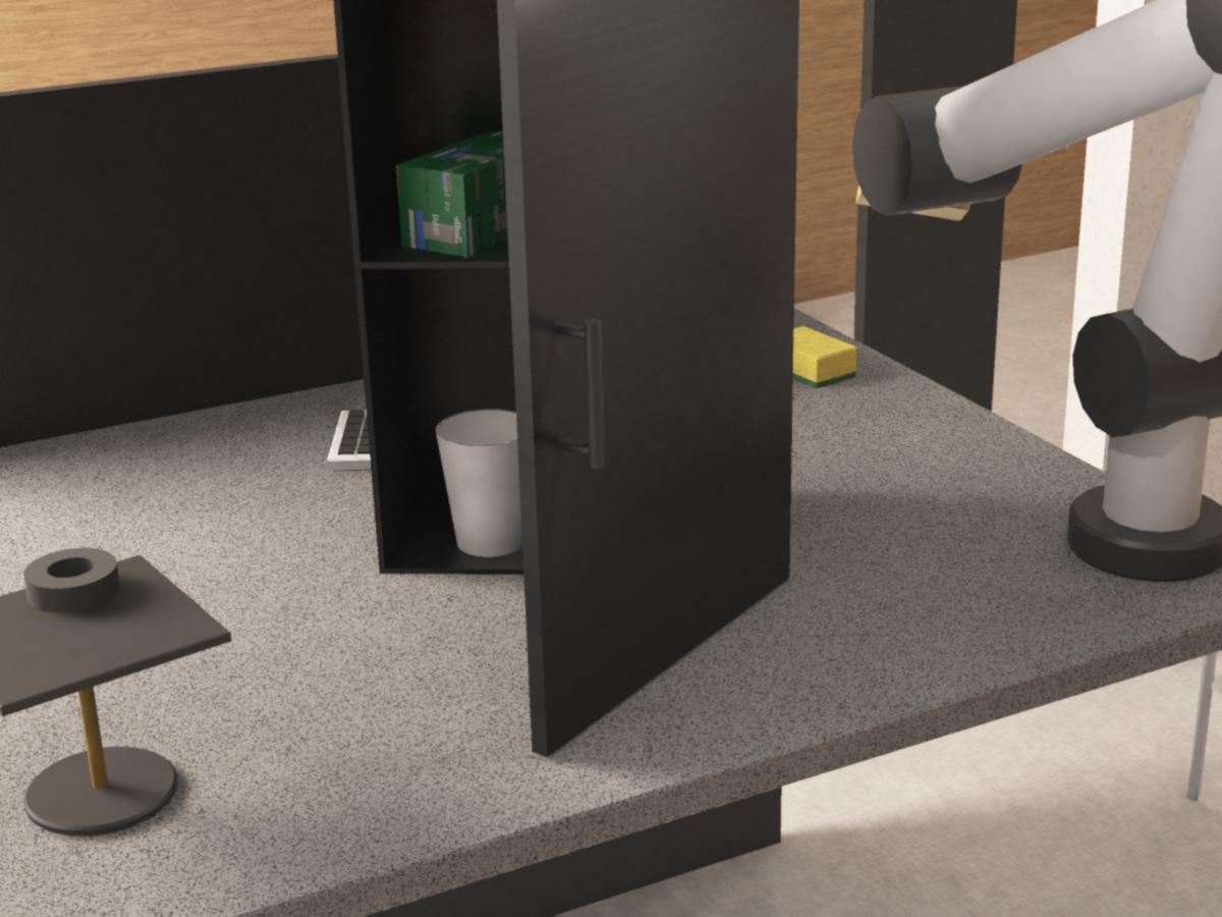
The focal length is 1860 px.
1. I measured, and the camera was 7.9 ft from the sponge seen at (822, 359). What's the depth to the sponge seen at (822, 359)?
7.9 ft.
